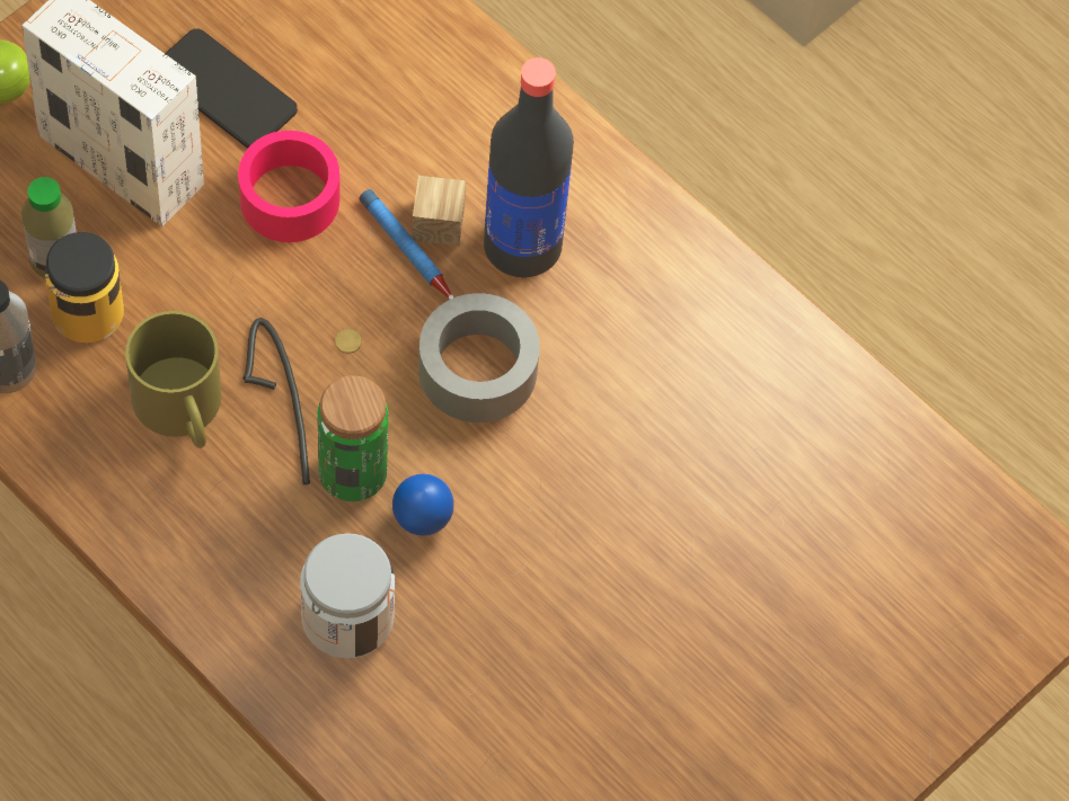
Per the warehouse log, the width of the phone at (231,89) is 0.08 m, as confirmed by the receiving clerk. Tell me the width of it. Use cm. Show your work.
Physical size: about 8.0 cm (from the question)
There's nothing to calculate: the width is 8.0 cm.
